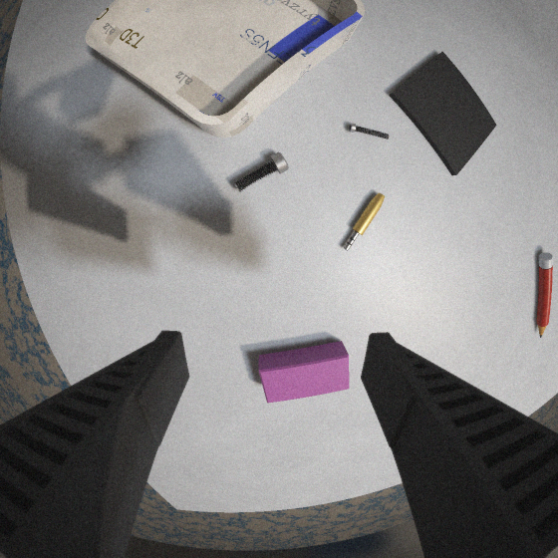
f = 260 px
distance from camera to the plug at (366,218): 15.3 cm
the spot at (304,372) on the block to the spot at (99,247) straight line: 17.3 cm
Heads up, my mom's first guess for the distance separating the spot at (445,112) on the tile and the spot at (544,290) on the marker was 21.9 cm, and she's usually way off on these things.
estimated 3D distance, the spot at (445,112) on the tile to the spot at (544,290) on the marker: 21.8 cm
